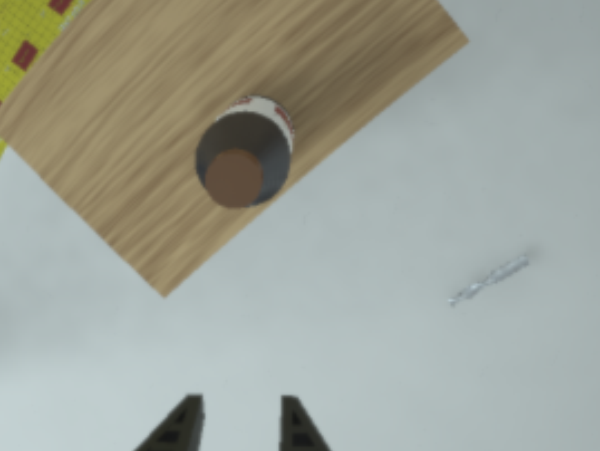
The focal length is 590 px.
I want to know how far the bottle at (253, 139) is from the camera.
0.33 meters

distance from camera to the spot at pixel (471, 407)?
0.539 meters

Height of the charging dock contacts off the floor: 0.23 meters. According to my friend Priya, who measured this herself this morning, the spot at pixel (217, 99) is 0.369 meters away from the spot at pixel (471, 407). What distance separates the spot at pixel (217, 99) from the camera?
0.447 meters

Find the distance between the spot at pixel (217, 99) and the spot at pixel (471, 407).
0.369 meters

